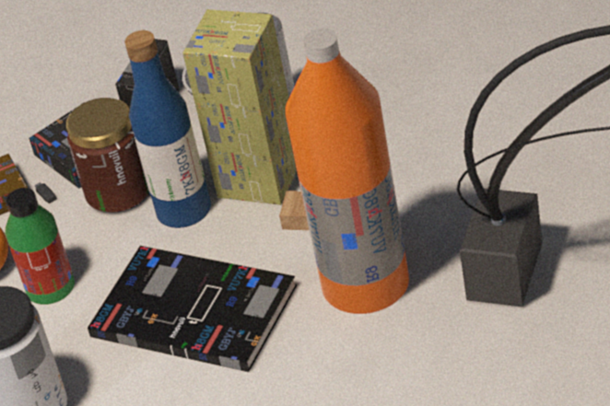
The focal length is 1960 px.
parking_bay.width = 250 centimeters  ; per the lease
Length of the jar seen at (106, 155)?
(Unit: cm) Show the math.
Depth ≈ 208.1 cm
Edge pixels: (92, 99), (119, 211)
Size in the image = √((119 - 92)² + (211 - 99)²) = 115 px
Actual size = depth × size in the image / focal length = 208.1 × 115 / 1960 = 12.2 cm
